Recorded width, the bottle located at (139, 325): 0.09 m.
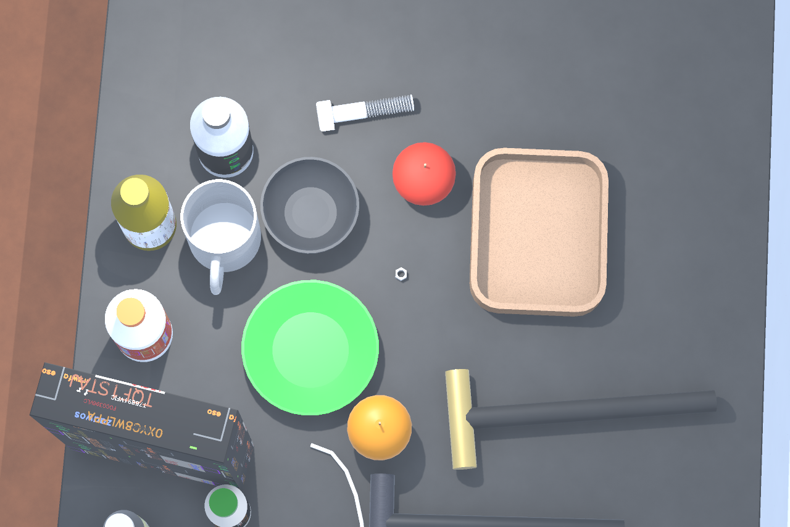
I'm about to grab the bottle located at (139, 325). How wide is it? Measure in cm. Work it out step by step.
Physical span = 9.0 cm (as stated)
No estimate is needed, so the answer is 9.0 cm.
